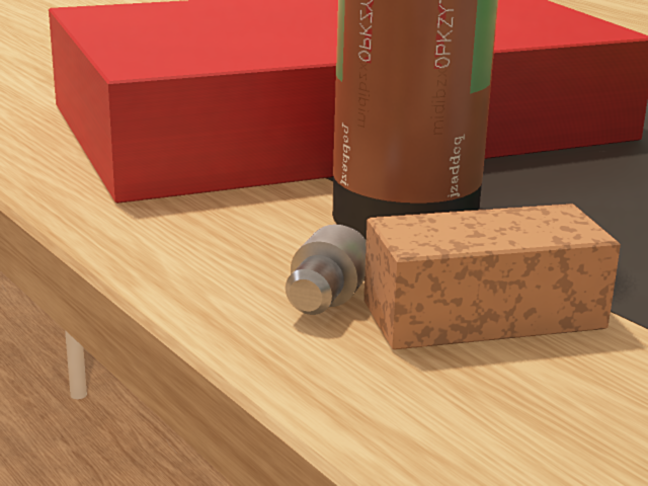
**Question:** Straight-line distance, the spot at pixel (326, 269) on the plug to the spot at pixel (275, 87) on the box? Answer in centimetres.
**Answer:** 10.8

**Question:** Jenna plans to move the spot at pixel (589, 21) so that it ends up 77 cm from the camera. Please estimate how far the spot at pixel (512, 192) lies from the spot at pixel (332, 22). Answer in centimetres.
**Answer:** 11.1

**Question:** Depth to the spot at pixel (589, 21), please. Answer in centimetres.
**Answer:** 45.8

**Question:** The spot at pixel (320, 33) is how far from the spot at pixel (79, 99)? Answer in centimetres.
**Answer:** 9.8

